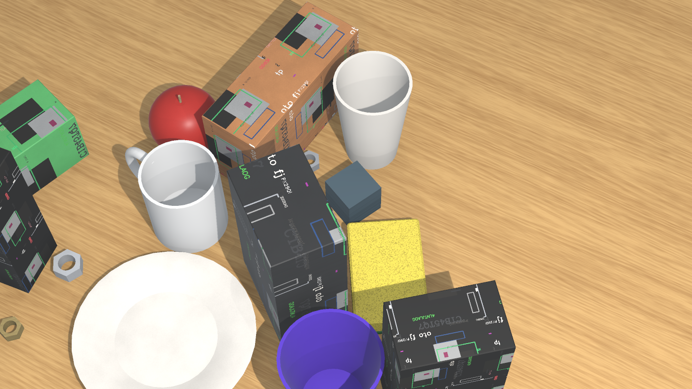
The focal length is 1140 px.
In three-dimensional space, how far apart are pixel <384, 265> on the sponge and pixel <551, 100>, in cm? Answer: About 27.8 centimetres
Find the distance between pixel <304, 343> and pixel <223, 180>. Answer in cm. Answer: About 23.3 centimetres
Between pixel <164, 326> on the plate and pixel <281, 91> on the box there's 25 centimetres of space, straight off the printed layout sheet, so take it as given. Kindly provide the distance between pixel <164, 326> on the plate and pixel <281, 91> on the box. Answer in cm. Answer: 25 centimetres
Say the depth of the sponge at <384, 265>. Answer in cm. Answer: About 107.3 centimetres
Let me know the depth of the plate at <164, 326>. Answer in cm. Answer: About 107.1 centimetres
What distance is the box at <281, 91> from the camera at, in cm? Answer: About 109.2 centimetres
